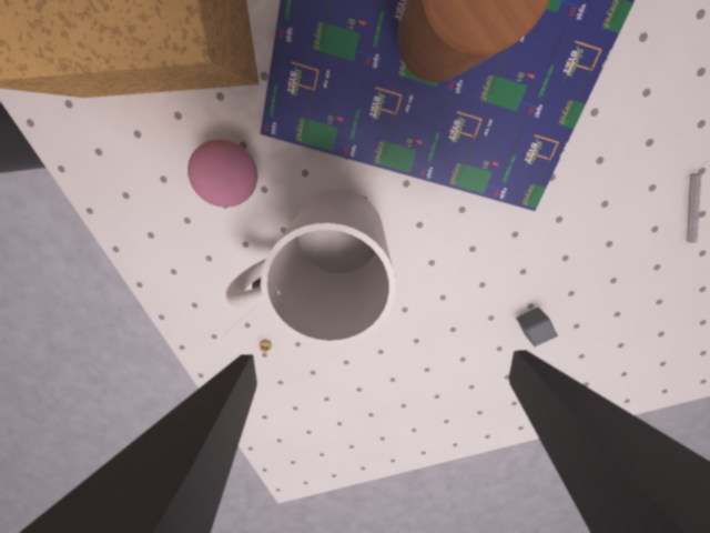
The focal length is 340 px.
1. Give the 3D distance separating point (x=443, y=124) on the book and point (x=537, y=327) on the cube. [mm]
about 168 millimeters
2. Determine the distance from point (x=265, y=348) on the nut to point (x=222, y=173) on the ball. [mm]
about 157 millimeters
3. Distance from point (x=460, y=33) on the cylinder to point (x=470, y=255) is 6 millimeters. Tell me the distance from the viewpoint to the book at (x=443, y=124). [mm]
about 219 millimeters
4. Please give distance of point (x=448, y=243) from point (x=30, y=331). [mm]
about 1811 millimeters
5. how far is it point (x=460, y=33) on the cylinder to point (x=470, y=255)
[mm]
6 millimeters can't be right. It looks like about 165 millimeters.
